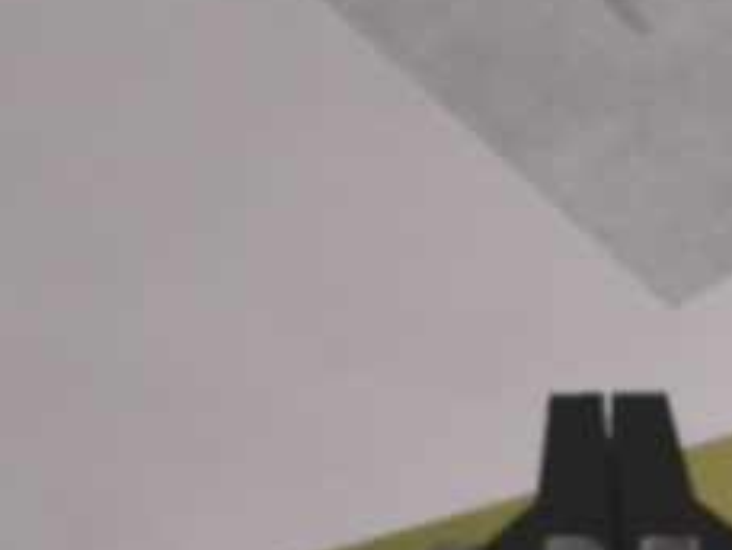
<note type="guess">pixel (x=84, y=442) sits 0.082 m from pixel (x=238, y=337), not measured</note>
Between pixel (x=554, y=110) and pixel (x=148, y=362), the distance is 0.171 m.
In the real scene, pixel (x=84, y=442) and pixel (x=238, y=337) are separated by 0.09 m, point to point.
